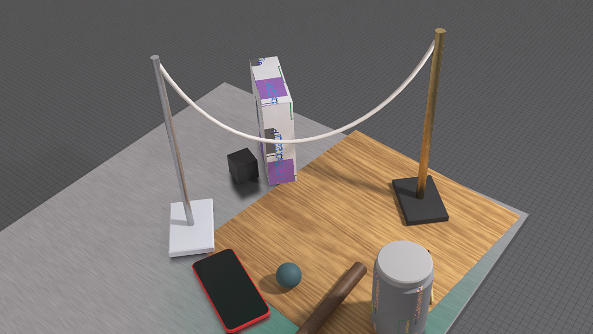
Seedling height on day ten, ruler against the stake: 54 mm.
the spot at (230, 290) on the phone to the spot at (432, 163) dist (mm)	1403
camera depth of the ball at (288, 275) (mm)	1007
